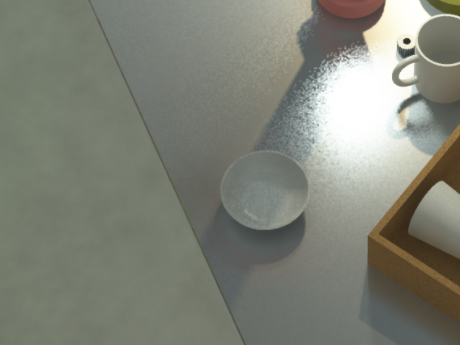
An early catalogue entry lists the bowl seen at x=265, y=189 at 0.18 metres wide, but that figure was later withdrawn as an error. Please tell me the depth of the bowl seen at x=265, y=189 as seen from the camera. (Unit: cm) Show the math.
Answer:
Physical size ≈ 11.3 cm
Endpoints: (220, 190), (309, 190)
Apparent size = 309 - 220 = 89 px
Focal length ≈ 2210 px
Distance = focal length · physical size / apparent size = 2210 · 11.3 / 89 = 280.6 cm
